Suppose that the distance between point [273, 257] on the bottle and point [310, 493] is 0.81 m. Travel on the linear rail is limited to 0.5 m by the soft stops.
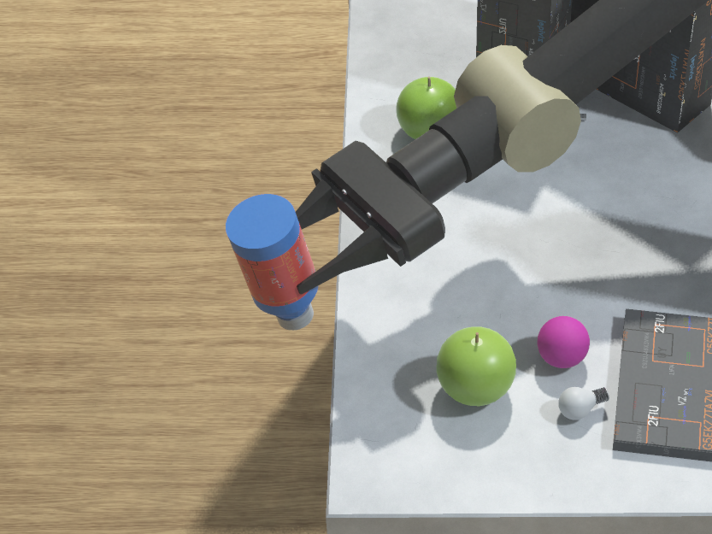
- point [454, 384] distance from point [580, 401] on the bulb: 0.09 m
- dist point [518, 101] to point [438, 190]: 0.09 m
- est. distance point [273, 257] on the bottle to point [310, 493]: 0.81 m
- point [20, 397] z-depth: 2.04 m
